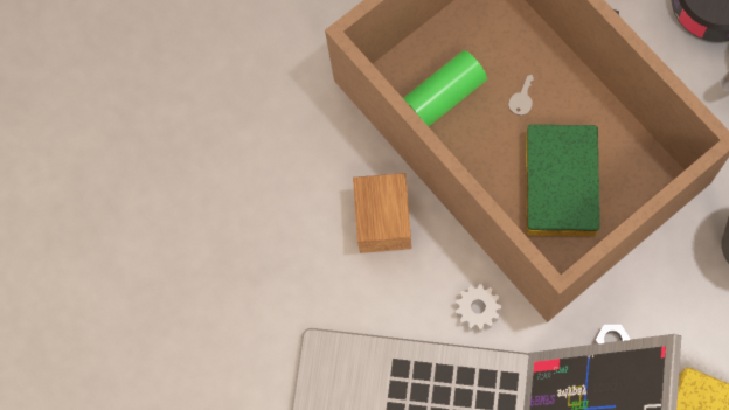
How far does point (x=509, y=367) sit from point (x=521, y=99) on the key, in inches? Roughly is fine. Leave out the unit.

10

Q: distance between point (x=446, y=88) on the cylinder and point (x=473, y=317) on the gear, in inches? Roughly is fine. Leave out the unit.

8

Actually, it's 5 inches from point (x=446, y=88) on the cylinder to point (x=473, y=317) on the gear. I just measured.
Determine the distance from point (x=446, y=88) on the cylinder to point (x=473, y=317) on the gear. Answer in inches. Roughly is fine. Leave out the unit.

5

